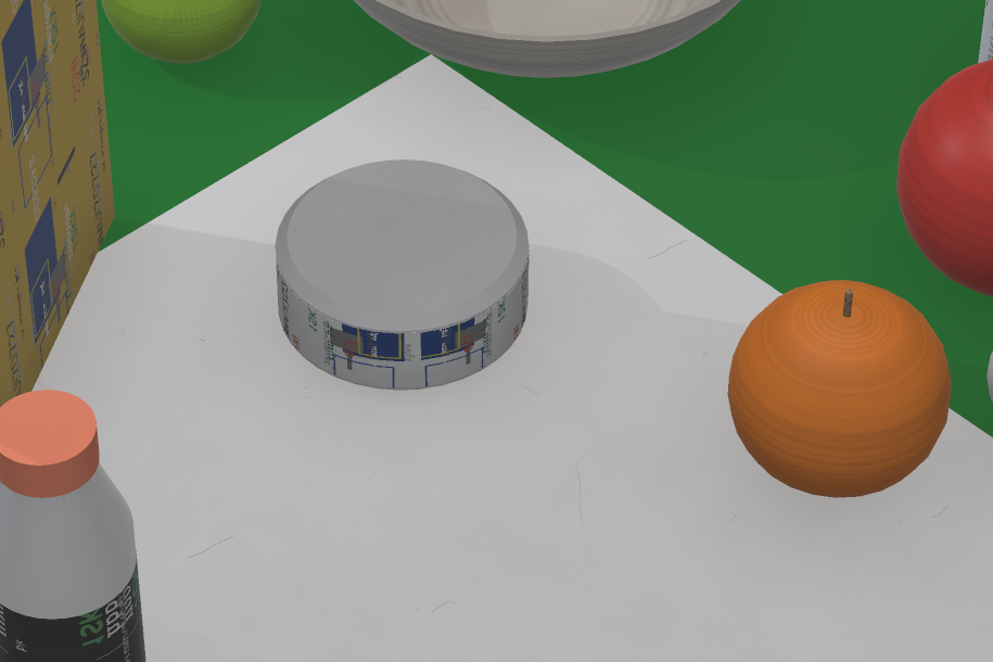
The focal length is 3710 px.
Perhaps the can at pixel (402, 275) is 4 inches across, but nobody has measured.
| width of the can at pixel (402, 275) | 3 inches. |
